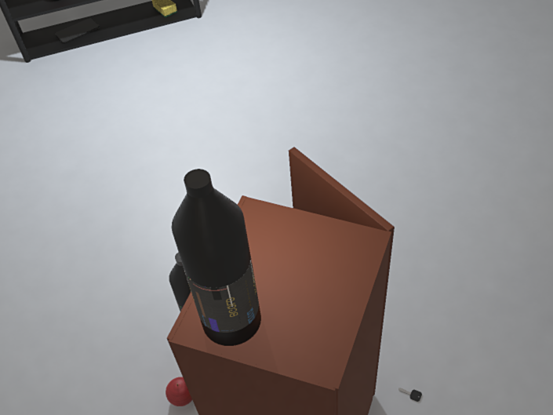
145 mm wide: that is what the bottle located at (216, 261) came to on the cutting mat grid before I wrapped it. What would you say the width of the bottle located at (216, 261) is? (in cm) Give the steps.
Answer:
True span: about 14.5 cm (given)
There's nothing to calculate: the width is 14.5 cm.
